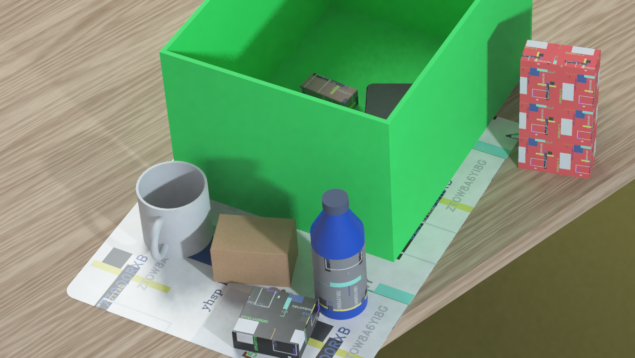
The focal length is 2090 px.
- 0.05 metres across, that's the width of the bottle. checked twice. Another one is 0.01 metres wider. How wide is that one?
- Going by the figure you gave, it's 0.06 metres.
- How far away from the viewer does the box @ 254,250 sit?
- That's 1.99 metres.
